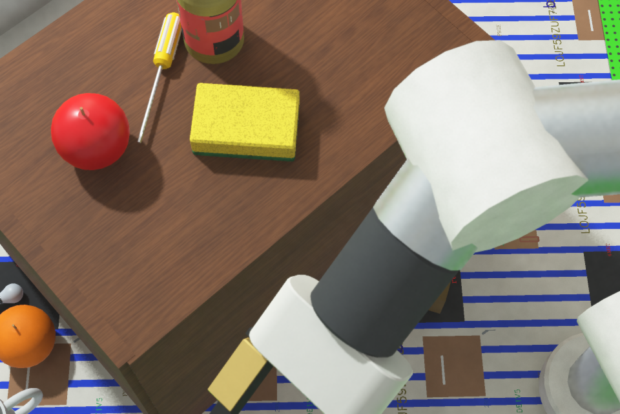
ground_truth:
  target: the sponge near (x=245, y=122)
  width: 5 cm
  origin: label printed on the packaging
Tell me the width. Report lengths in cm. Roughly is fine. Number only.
5

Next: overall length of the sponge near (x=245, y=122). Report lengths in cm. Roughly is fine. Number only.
7

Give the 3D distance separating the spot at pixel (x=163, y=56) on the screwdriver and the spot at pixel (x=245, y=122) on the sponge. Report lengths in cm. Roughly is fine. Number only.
8

